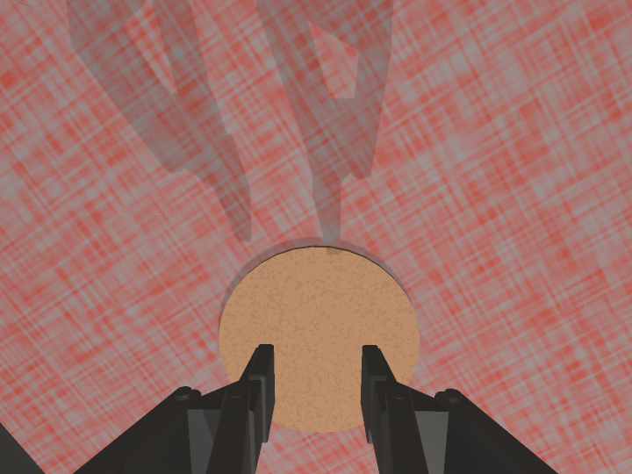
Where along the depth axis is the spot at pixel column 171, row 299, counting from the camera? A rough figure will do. approx. 19 centimeters
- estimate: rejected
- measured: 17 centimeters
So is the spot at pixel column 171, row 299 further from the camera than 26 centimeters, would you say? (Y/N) N
